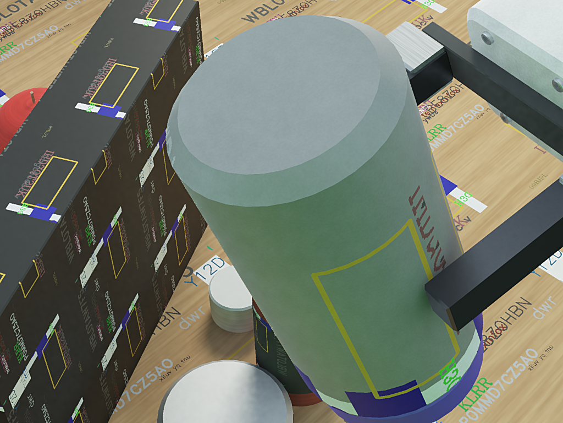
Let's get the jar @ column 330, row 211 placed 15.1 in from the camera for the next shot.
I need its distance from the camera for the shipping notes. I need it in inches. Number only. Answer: 11.1
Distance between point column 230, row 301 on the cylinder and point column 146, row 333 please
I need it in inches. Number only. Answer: 2.4
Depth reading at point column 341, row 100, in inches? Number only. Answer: 11.2
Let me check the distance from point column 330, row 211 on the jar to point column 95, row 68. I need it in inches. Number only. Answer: 15.4
